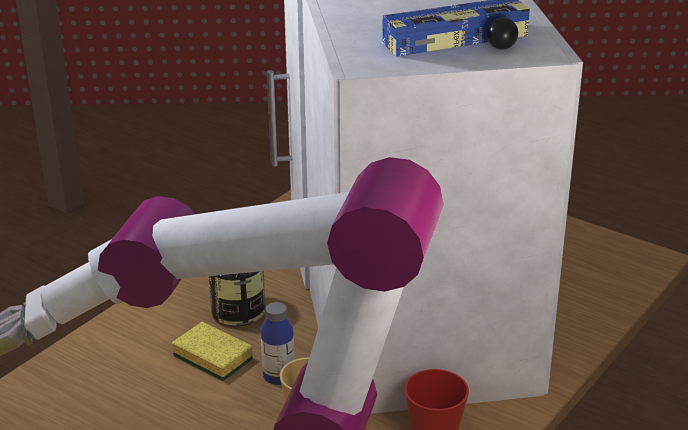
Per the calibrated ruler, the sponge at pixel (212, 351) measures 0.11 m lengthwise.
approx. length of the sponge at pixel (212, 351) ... 0.11 m
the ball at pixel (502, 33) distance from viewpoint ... 1.46 m
